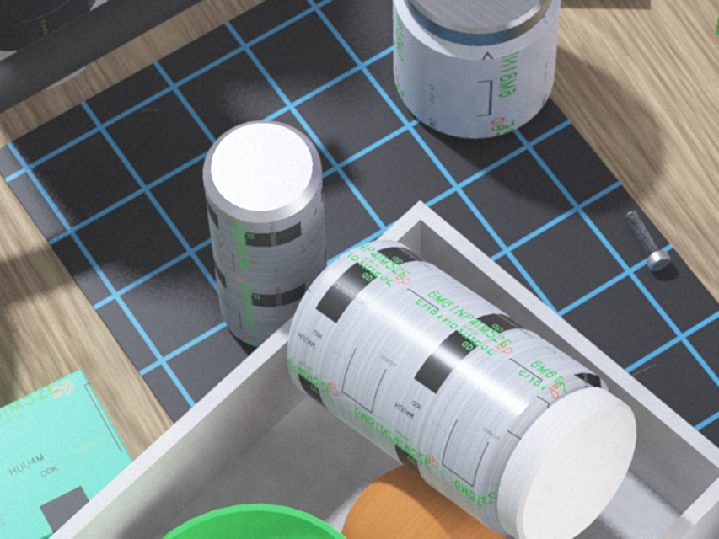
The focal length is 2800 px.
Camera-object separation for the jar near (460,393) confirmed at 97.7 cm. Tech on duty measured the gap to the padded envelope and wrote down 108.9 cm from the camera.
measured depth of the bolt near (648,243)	113 cm
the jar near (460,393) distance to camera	97.7 cm
